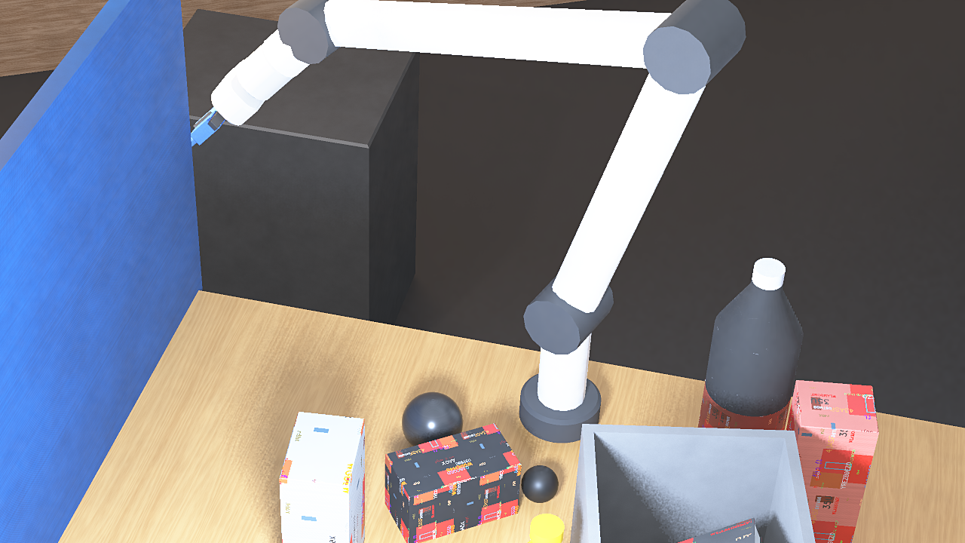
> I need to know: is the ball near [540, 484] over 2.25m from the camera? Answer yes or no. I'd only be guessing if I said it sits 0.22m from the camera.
No
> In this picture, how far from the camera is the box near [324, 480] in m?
1.68m
